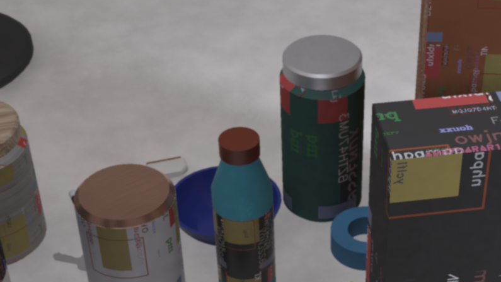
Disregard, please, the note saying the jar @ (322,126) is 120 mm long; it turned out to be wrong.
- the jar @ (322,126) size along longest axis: 156 mm.
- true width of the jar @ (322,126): 67 mm.
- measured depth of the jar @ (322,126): 889 mm.
